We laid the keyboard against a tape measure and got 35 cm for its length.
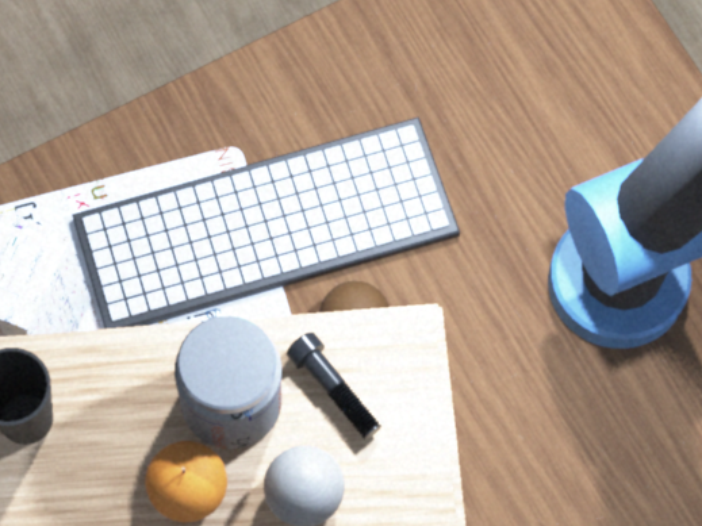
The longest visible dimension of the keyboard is 35 cm.
